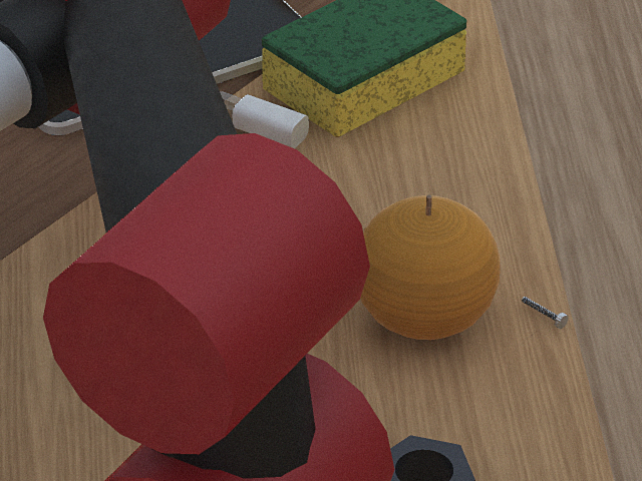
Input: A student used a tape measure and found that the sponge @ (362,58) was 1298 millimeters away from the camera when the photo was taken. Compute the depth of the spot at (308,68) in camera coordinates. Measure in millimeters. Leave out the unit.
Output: 1292
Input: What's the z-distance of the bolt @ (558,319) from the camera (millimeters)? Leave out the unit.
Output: 1189
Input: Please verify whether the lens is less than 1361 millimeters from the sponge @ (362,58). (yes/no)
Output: Yes
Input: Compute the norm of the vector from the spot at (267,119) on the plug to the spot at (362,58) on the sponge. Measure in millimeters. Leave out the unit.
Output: 54
